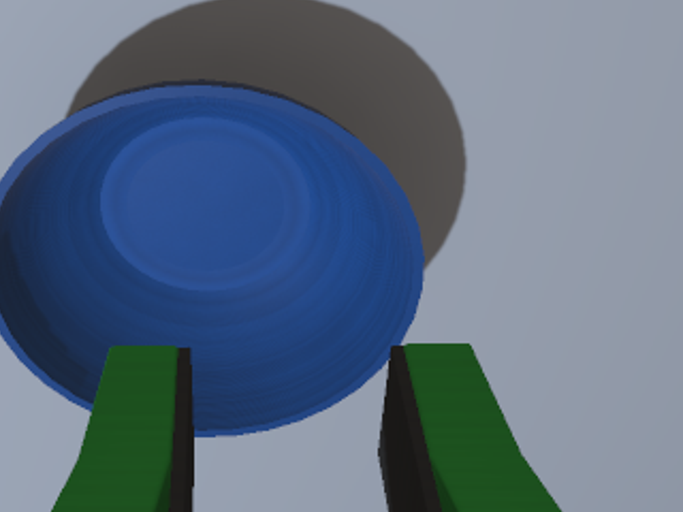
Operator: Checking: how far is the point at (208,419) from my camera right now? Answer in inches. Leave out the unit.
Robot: 11.5
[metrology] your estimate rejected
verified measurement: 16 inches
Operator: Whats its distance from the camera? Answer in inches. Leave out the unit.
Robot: 16
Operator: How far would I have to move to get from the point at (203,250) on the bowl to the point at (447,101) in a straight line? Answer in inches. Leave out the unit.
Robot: 4.8
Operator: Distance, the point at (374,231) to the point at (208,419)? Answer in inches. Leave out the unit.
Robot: 4.4
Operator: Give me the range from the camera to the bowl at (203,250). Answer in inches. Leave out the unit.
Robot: 16.1
